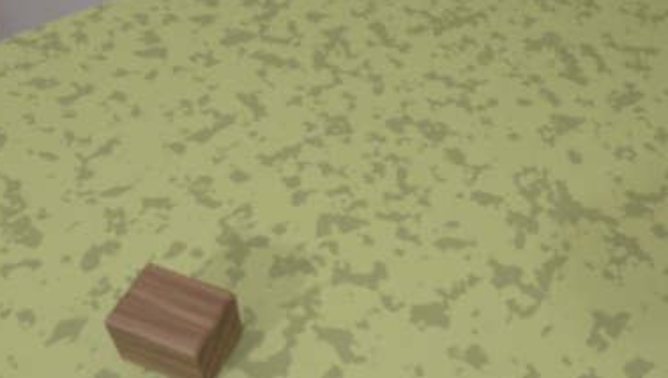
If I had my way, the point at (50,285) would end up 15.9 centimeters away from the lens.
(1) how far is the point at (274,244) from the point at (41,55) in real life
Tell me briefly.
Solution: 19.6 centimeters
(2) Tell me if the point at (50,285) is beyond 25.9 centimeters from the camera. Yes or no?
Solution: Yes
